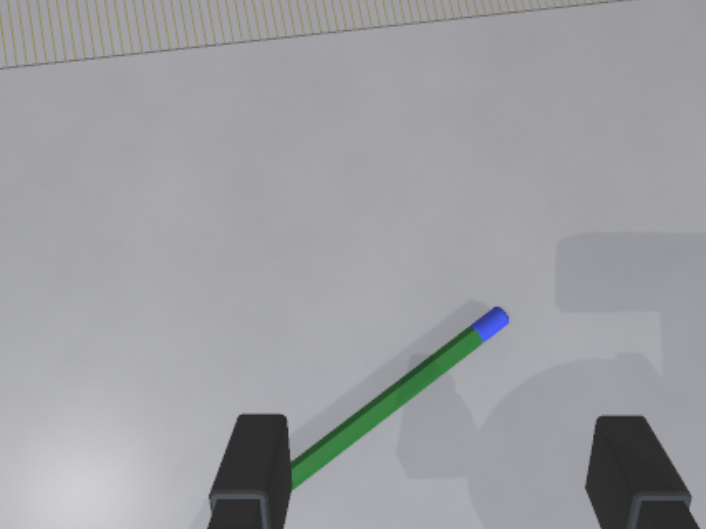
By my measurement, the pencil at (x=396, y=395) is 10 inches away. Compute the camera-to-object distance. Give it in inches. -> 10 inches
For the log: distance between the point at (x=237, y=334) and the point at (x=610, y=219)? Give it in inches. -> 7 inches
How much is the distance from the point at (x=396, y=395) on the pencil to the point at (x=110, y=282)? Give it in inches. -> 5 inches
